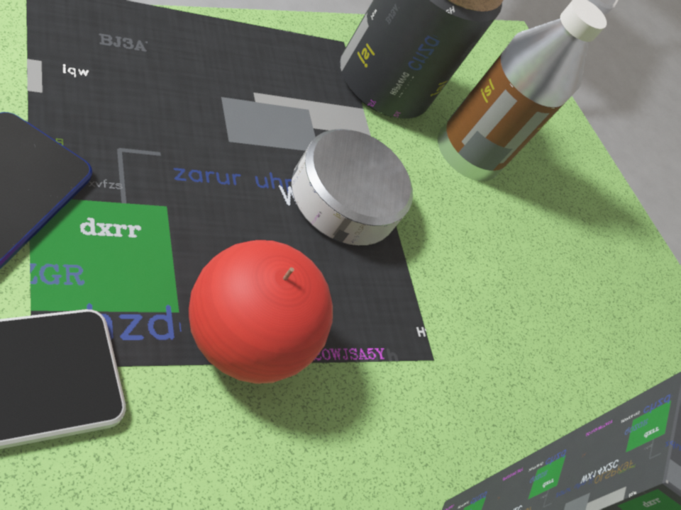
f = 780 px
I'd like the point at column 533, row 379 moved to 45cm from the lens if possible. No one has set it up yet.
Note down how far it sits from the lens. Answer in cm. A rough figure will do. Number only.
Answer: 57
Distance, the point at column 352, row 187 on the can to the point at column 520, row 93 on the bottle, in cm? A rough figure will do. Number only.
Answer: 15
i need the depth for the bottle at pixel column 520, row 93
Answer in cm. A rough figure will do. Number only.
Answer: 58
